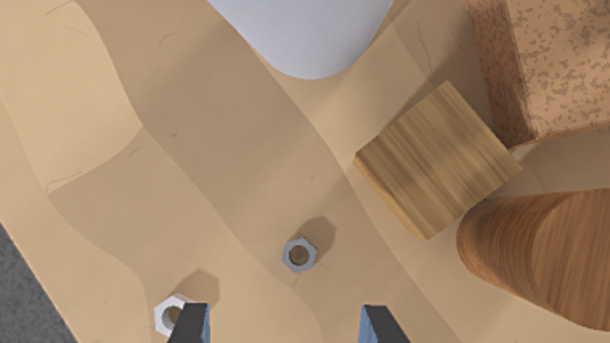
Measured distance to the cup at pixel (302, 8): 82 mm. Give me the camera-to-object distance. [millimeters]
82 mm

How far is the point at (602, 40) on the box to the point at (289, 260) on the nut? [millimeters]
about 92 mm

